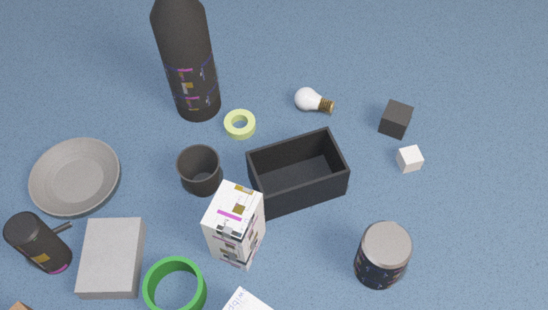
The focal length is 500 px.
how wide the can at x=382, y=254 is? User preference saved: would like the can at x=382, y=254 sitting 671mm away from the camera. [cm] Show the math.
Depth ≈ 71.3 cm
Endpoints: (359, 243), (405, 266)
Apparent size = √((405 − 359)² + (266 − 243)²) = 51 px
True size = depth × apparent size / focal length = 71.3 × 51 / 500 = 7.3 cm
